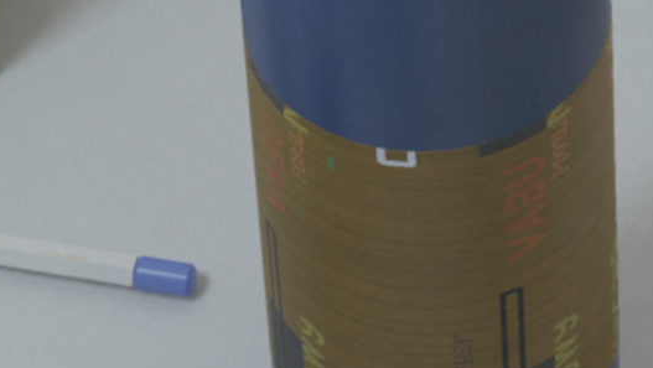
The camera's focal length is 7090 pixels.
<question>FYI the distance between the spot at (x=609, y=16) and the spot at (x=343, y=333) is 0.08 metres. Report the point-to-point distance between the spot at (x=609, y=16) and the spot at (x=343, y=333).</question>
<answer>0.08 metres</answer>
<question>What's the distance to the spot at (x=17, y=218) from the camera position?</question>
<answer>~1.37 metres</answer>
